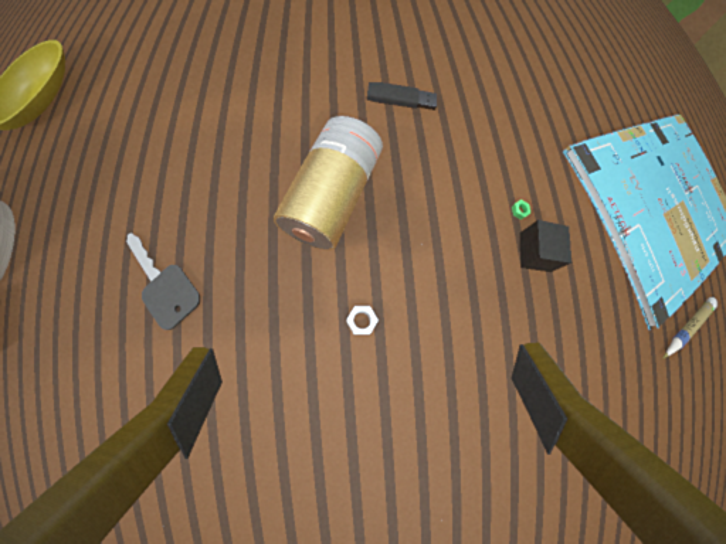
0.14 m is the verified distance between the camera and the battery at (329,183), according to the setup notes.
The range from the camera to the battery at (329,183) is 0.14 m.
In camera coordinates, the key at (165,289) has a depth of 0.149 m.
